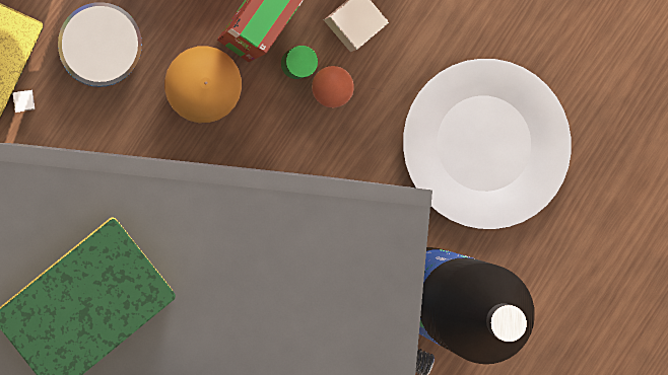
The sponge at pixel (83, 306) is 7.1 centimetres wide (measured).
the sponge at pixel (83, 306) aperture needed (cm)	7.1
